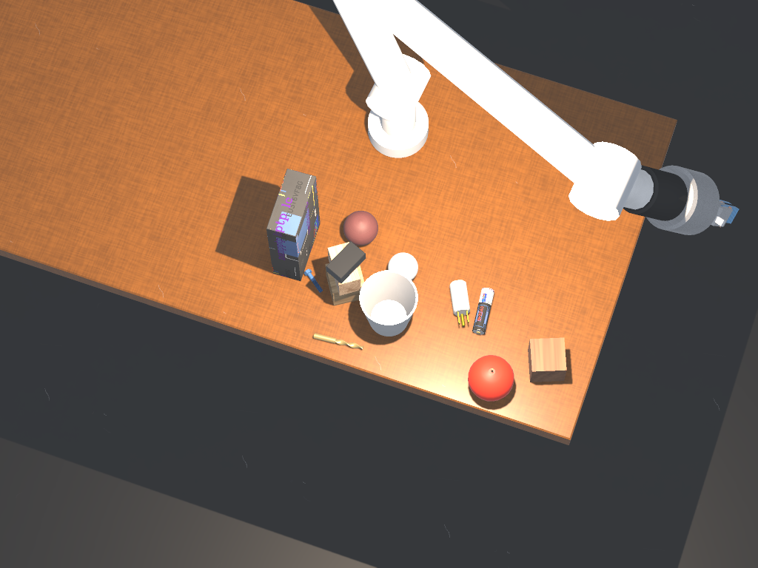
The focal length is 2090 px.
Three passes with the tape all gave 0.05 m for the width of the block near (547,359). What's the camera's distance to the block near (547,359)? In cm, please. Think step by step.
Real size = 5.0 cm, as given
Edge pixels: (529, 360), (565, 359)
Size in the image = √((565 - 529)² + (360 - 359)²) = 36 px
Distance from the camera = focal length · real size / size in the image = 2090 · 5.0 / 36 = 290.3 cm
